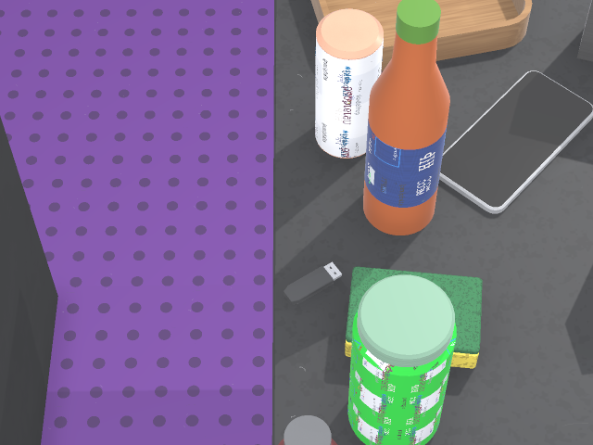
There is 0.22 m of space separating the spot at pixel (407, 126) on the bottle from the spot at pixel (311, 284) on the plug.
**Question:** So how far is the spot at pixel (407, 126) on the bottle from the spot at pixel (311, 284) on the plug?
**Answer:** 0.22 m.

